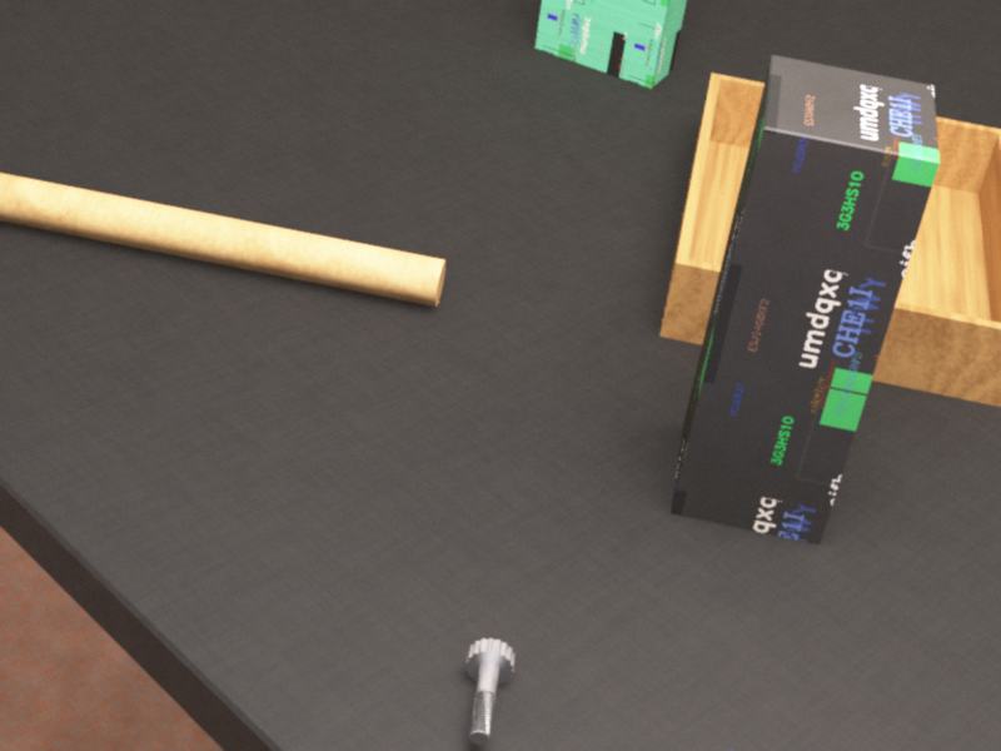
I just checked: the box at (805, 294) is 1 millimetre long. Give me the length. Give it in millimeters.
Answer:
I think there's been a mix-up: it looks like 210 millimetres, not 1 millimetre.
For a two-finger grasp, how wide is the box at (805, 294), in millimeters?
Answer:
73 millimetres.
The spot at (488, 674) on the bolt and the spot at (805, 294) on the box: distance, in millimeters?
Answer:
203 millimetres.
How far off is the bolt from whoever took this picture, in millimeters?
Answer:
671 millimetres.
